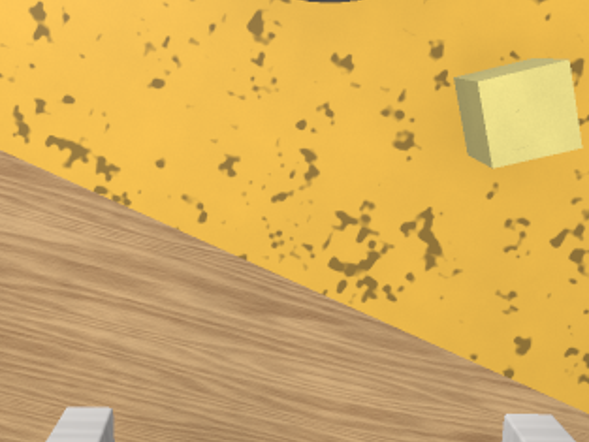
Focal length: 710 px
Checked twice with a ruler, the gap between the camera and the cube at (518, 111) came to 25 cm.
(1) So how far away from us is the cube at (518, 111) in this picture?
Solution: 25 cm
